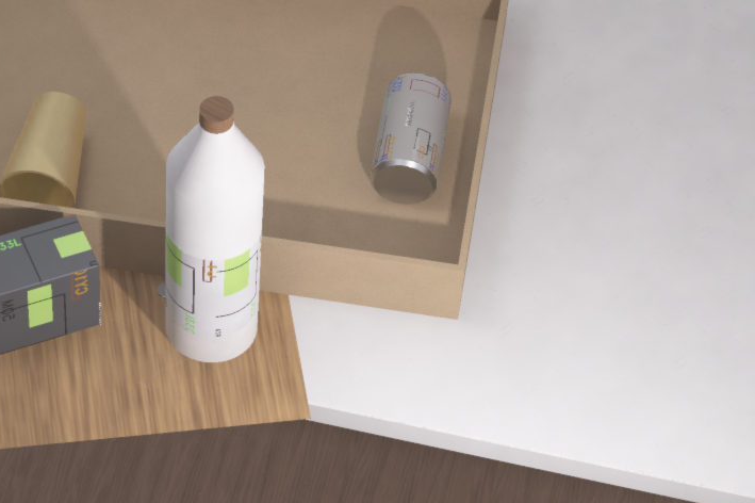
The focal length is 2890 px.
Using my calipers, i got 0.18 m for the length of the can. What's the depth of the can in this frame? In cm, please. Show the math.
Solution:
Physical size ~ 18.0 cm (your figure)
Opposite edges: (399, 202), (422, 74)
Size in pixels = sqrt((422 - 399)**2 + (202 - 74)**2) = 130 px
Distance = focal length * physical size / size in pixels = 2890 * 18.0 / 130 = 400.2 cm
